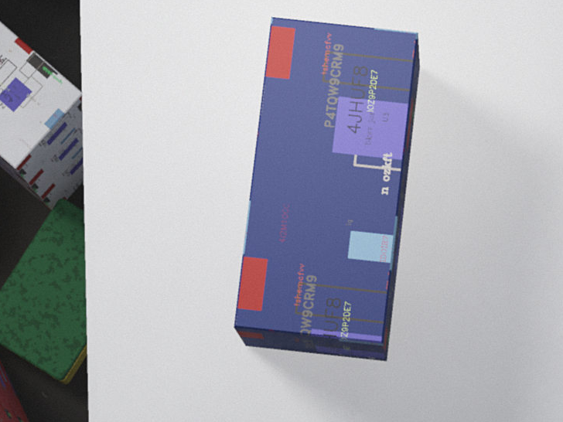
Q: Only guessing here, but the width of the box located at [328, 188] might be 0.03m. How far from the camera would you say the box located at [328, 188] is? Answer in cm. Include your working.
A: Real size ≈ 6.4 cm
Opposite edges: (251, 180), (404, 197)
Apparent size = √((404 − 251)² + (197 − 180)²) = 154 px
Focal length ≈ 3080 px
Distance from the camera = focal length × real size / apparent size = 3080 × 6.4 / 154 = 128.0 cm
